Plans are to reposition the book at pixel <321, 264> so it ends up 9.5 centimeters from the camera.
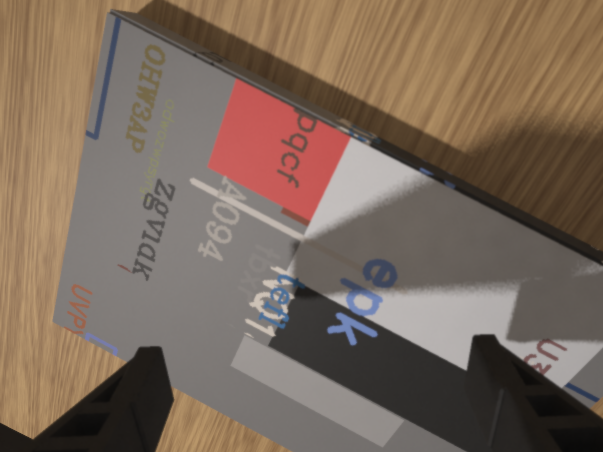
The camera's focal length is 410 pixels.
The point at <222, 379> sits 15.6 centimeters from the camera.
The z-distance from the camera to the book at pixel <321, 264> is 12.6 centimeters.
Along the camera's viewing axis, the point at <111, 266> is 15 centimeters out.
